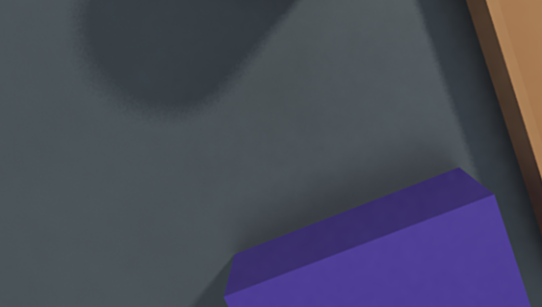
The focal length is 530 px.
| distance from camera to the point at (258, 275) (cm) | 18.4 |
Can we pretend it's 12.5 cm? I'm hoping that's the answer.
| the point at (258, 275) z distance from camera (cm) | 18.4 |
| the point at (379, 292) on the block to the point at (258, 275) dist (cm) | 4.2 |
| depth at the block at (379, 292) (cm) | 17.7 |
